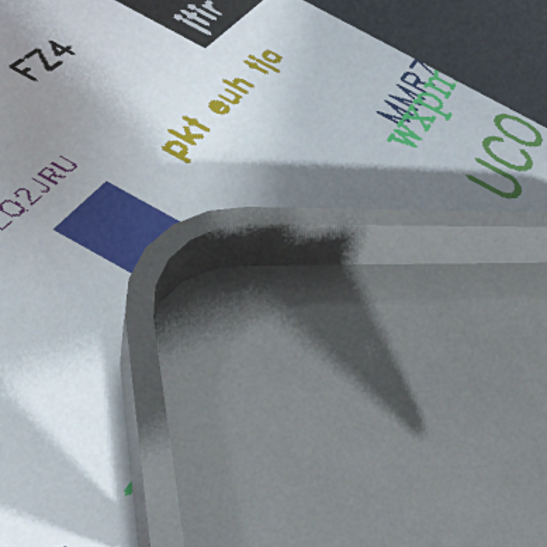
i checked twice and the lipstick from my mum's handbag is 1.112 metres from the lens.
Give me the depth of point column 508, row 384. 0.221 metres or so.
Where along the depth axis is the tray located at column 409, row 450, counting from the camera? Looks like 0.198 metres.
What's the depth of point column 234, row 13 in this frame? That's 0.321 metres.
